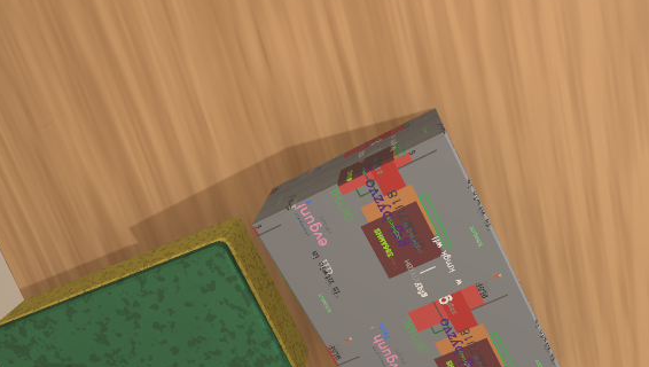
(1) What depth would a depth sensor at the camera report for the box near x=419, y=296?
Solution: The depth is 7.4 inches.
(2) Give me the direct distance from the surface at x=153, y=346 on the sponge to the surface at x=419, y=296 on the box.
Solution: Straight line: 4 inches.
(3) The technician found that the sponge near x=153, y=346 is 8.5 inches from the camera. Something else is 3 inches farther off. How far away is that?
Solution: That comes to 11.5 inches.
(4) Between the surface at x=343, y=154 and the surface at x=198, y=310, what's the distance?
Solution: 3 inches
